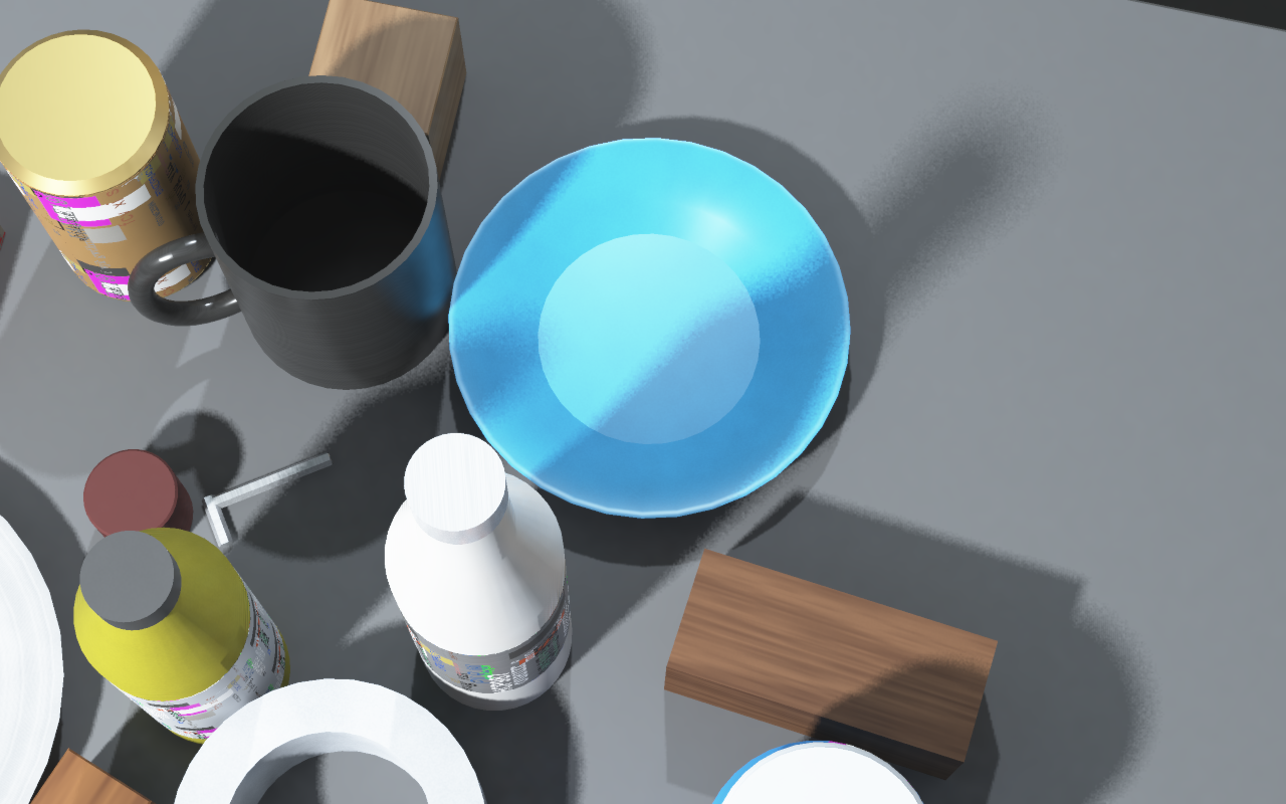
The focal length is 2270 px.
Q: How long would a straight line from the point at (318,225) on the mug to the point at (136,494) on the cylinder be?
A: 0.141 m
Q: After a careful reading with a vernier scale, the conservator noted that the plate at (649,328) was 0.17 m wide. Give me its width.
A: 0.17 m
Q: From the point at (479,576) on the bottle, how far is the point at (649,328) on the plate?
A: 0.244 m
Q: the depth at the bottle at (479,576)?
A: 0.764 m
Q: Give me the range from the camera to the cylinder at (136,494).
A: 0.926 m
